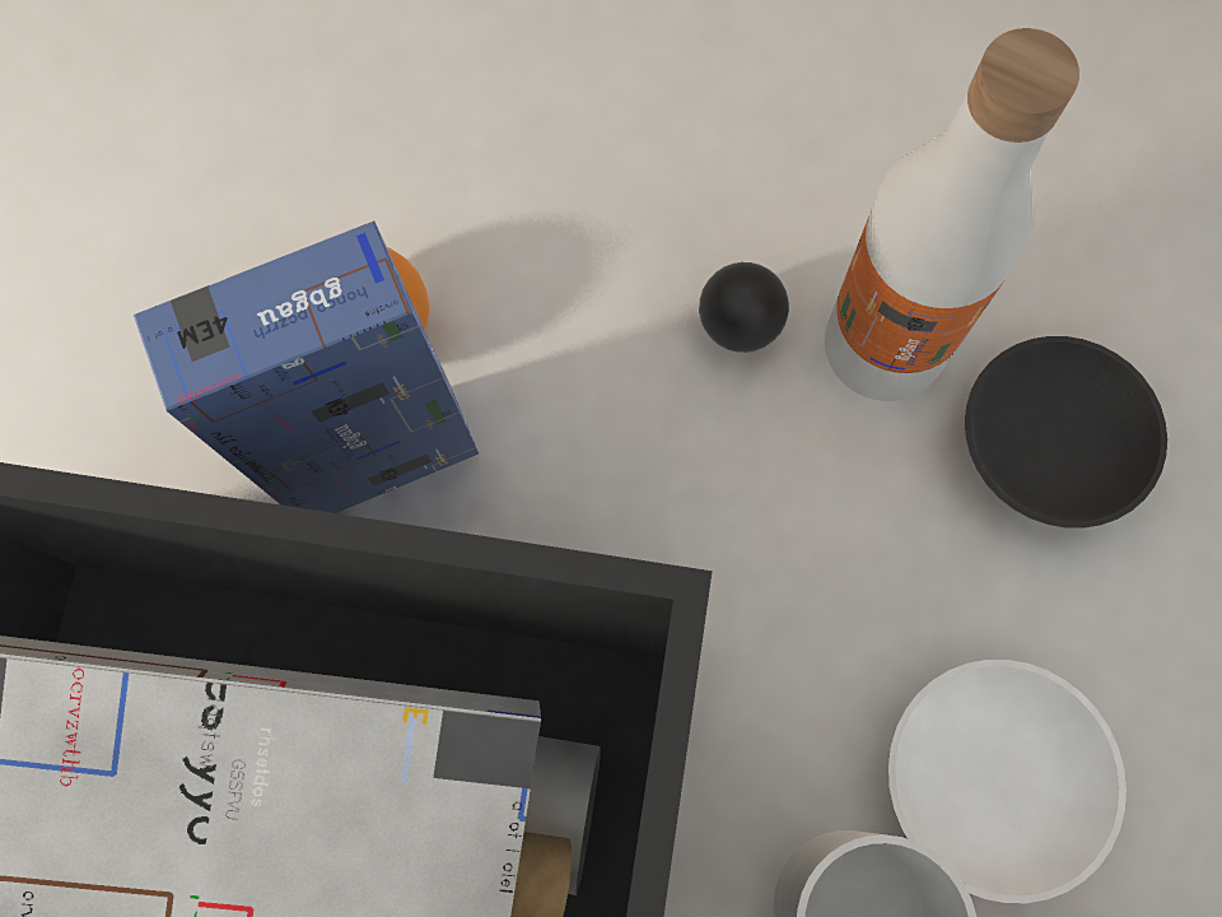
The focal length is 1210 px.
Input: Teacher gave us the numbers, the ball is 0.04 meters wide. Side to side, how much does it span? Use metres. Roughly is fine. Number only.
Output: 0.04
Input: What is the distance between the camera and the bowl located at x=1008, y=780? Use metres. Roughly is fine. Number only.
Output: 0.52
